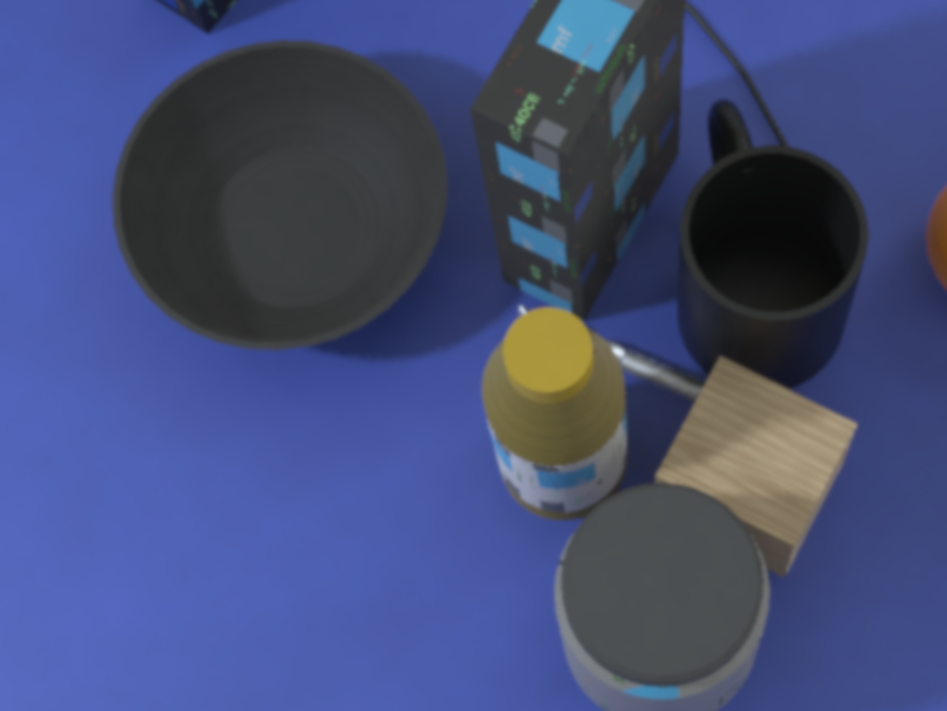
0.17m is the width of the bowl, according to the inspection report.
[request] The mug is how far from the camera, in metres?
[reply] 1.064
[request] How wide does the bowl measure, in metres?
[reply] 0.17
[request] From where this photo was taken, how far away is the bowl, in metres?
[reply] 1.078
